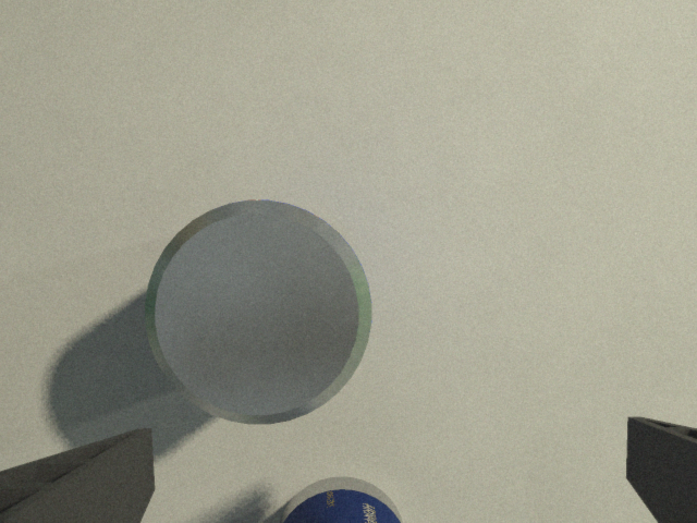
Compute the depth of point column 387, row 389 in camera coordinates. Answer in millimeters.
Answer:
303 mm
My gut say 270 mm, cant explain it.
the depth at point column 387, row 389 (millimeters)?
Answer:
303 mm
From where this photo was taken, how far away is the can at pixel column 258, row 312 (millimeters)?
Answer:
177 mm
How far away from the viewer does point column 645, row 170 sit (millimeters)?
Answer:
301 mm
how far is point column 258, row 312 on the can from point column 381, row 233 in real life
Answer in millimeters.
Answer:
132 mm
